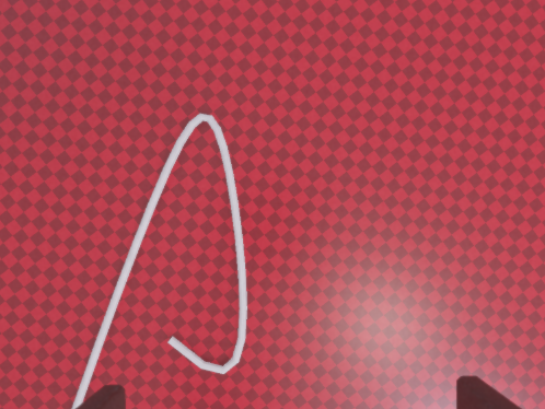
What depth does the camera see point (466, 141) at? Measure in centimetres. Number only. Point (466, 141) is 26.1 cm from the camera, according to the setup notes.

26.1

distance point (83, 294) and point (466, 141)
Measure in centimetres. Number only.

21.8

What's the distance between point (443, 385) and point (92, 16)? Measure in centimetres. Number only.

26.9

